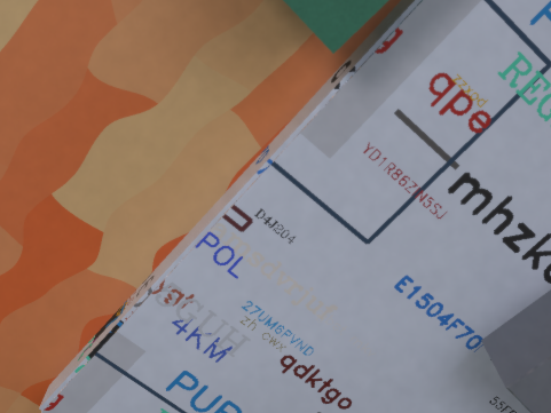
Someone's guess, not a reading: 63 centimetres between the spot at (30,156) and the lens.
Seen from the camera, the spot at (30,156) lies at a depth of 17 centimetres.
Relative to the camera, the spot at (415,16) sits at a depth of 15 centimetres.
